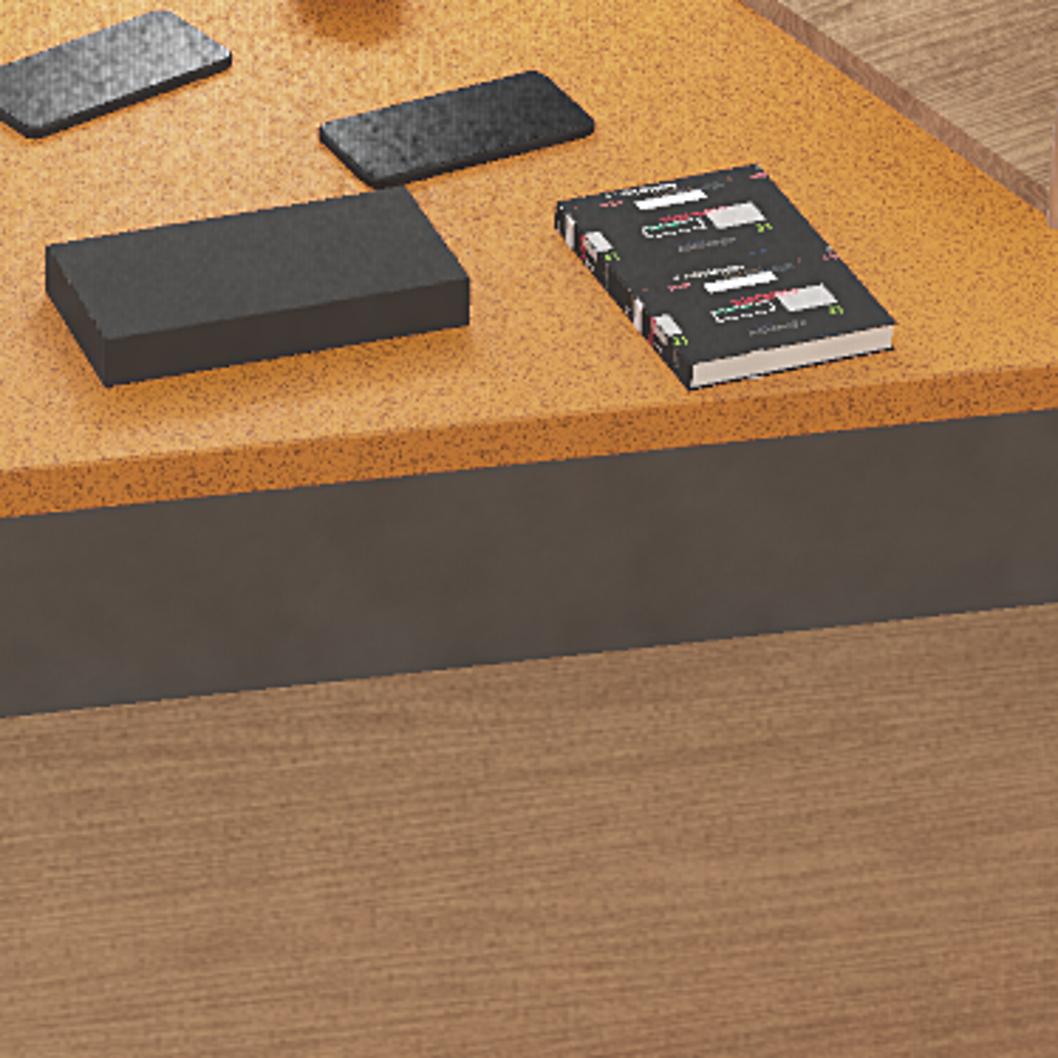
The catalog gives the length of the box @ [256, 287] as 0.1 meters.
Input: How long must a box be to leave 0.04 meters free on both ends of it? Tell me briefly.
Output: That comes to 0.18 meters.
